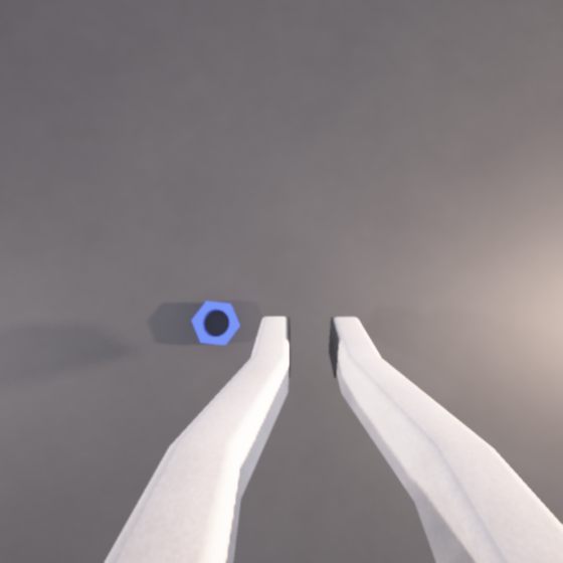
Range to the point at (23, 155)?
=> 16.7 centimeters.
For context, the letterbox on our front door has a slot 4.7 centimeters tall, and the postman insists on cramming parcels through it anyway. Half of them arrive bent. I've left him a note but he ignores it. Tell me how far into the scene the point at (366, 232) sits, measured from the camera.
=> 17.8 centimeters.
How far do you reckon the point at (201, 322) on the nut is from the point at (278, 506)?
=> 9.3 centimeters.
